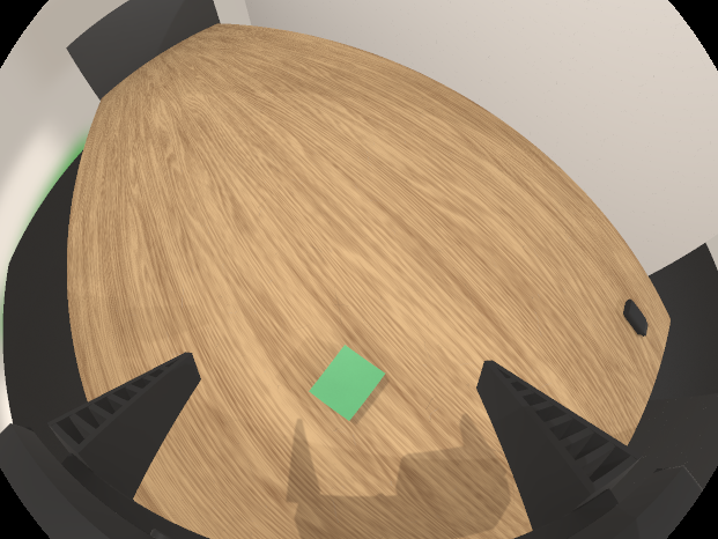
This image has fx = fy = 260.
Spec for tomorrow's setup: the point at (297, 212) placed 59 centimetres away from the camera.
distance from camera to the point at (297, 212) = 22 centimetres
